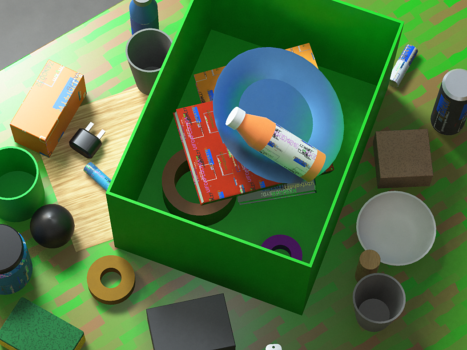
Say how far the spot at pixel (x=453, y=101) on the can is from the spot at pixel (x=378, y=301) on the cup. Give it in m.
0.32

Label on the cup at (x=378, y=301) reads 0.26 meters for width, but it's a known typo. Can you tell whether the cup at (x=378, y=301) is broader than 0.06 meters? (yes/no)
yes

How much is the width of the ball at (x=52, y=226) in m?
0.07

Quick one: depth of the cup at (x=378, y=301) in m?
2.25

